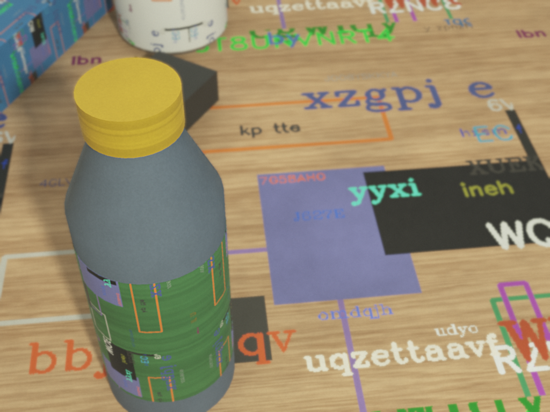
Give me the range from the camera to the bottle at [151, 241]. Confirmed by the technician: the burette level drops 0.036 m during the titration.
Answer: 0.238 m
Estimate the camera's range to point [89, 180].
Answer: 0.237 m
